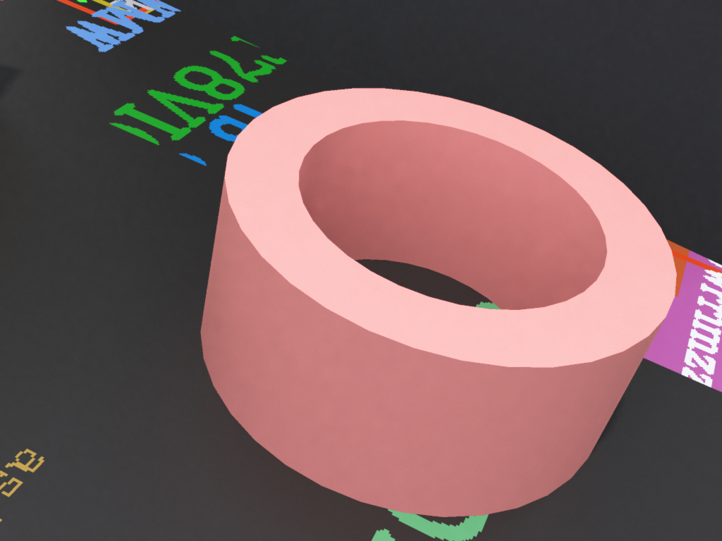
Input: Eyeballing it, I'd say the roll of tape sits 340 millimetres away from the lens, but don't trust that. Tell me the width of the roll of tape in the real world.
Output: 100 millimetres
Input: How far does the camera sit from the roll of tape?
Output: 188 millimetres
